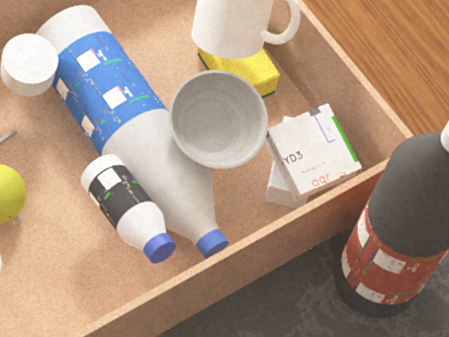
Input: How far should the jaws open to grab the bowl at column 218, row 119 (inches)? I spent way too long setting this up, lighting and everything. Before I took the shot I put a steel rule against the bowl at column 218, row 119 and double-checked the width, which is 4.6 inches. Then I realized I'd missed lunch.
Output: 4.6 inches
